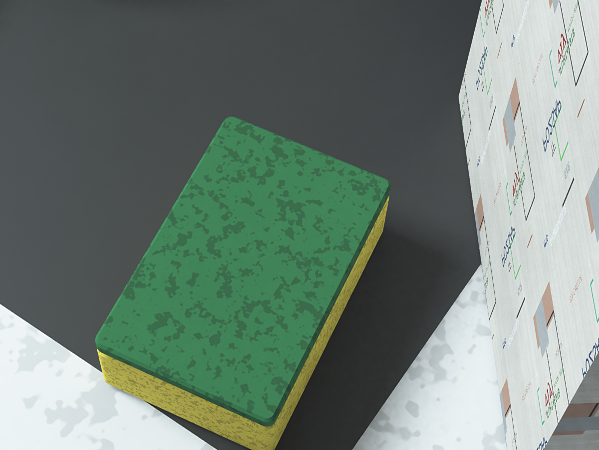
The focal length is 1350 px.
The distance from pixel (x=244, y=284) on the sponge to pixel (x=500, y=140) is 4 in.
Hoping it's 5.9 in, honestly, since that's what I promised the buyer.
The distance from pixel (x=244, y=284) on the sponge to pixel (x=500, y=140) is 4 in.
